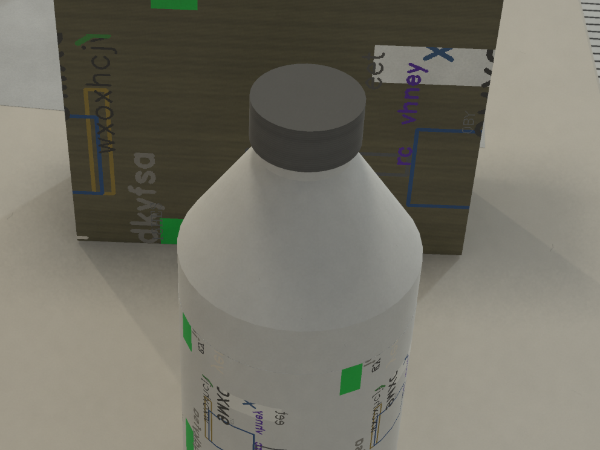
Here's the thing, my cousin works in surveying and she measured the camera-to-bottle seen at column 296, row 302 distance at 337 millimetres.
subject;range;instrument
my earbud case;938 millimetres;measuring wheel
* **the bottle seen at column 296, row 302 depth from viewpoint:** 337 millimetres
